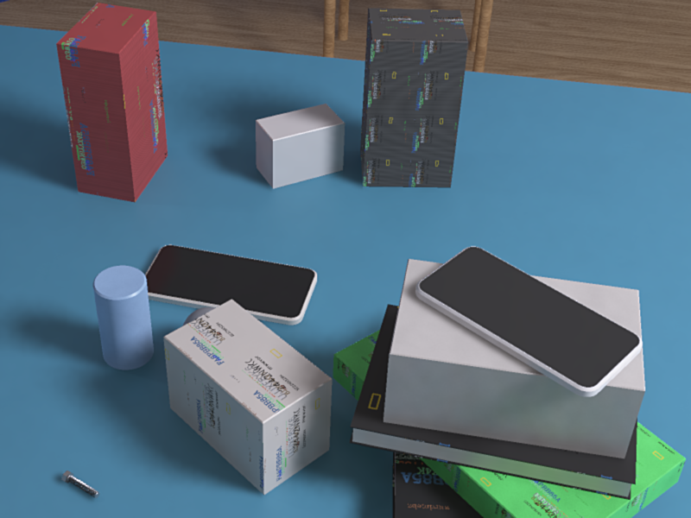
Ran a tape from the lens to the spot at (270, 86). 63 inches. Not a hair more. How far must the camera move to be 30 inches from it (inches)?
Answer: 33
